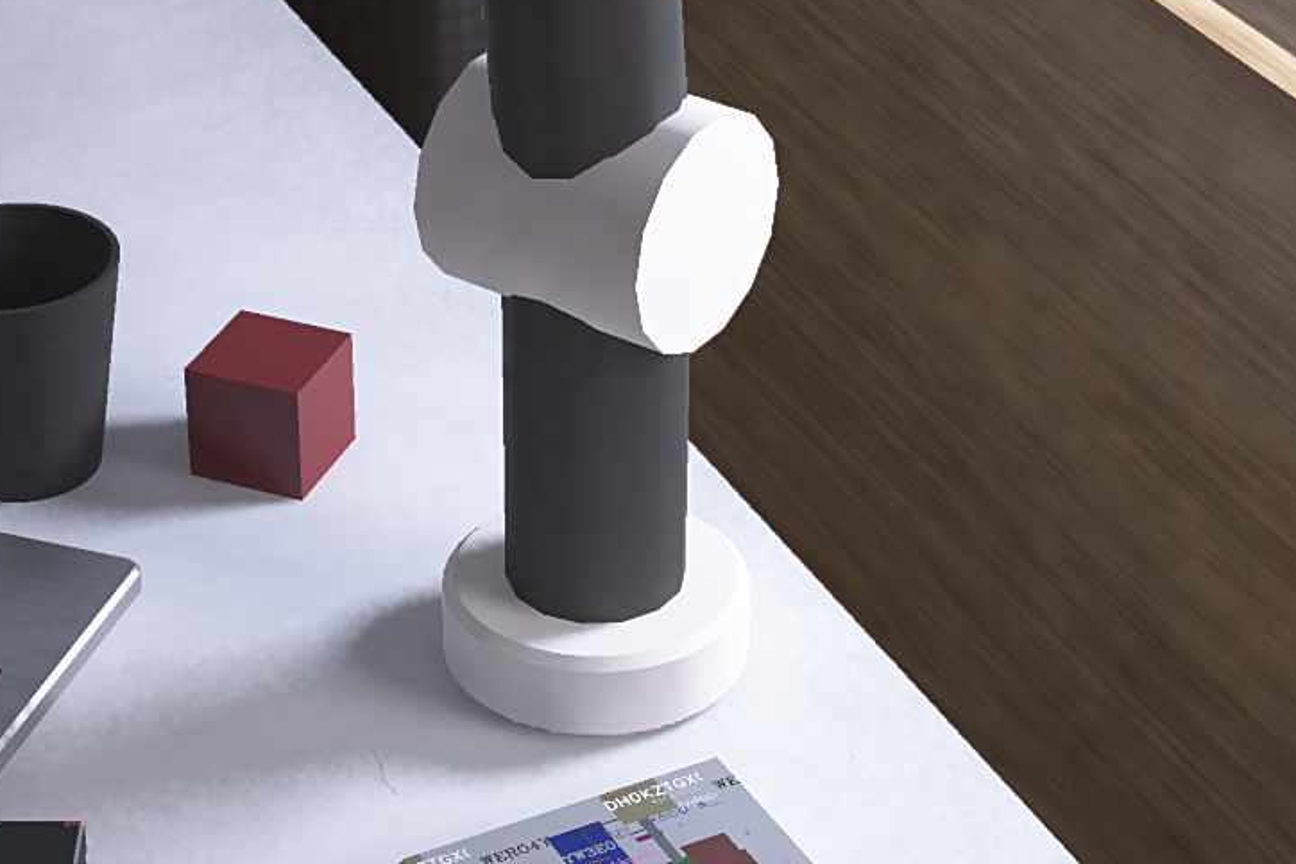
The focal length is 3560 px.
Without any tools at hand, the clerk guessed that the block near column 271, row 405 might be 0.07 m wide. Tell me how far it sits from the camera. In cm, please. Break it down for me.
Real size ≈ 7.1 cm
Edge pixels: (184, 386), (352, 422)
Apparent size = √((352 − 184)² + (422 − 386)²) = 172 px
Depth = focal length × real size / apparent size = 3560 × 7.1 / 172 = 147.0 cm
